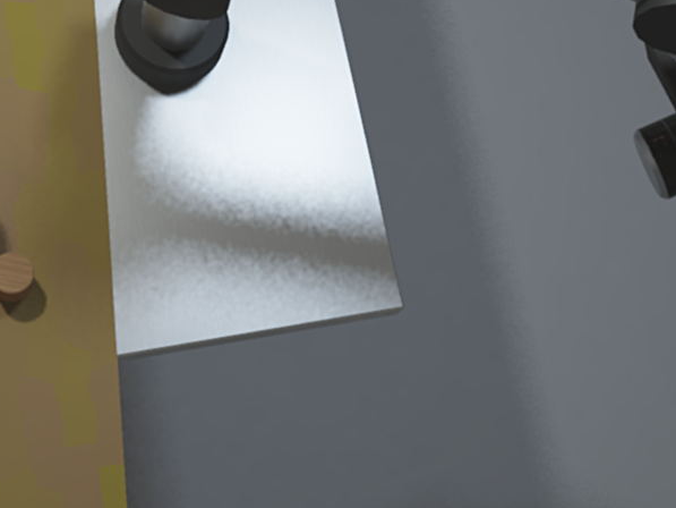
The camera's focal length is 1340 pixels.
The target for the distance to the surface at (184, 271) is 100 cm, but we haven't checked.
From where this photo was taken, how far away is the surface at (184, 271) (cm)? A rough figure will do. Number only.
113
